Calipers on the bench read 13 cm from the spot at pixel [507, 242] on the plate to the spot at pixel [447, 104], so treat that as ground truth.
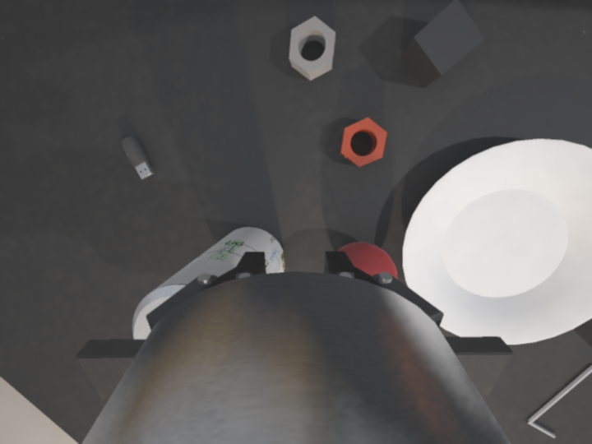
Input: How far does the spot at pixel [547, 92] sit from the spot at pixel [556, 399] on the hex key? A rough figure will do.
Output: 29 cm
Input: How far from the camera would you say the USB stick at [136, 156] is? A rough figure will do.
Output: 23 cm
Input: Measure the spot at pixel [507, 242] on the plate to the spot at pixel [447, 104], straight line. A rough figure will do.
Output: 13 cm
